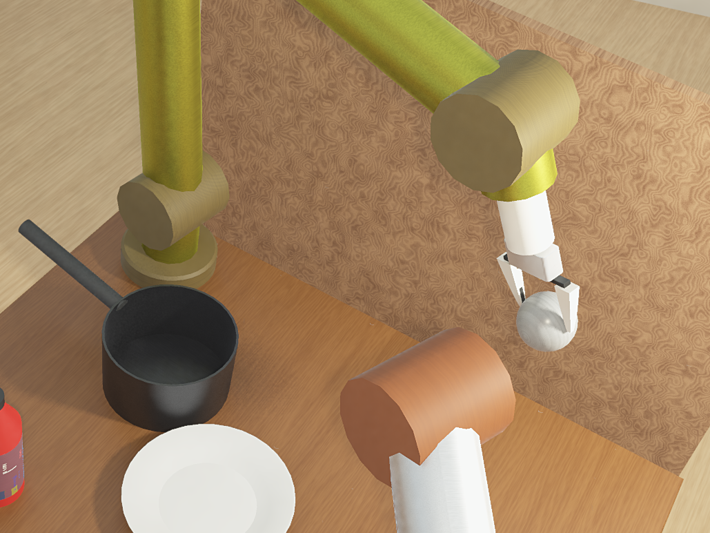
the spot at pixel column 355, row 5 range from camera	117 centimetres
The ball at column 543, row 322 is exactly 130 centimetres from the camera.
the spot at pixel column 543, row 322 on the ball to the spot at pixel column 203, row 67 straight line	78 centimetres
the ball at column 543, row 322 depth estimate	130 centimetres
